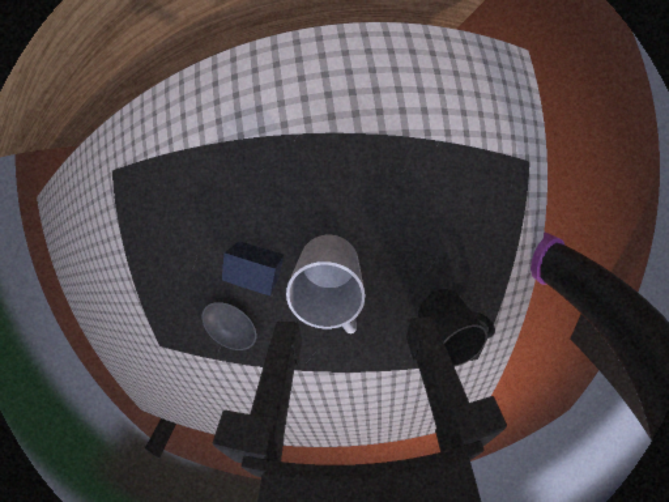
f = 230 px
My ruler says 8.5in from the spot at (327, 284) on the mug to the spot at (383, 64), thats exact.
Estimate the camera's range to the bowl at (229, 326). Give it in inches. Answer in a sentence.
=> The depth of the bowl at (229, 326) is 9.8in.
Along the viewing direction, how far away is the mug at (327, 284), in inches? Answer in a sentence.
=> In camera coordinates, the mug at (327, 284) has a depth of 8.8in.
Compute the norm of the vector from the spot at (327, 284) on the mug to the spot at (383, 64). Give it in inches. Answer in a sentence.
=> The 3D distance between the spot at (327, 284) on the mug and the spot at (383, 64) comes to 8.5in.
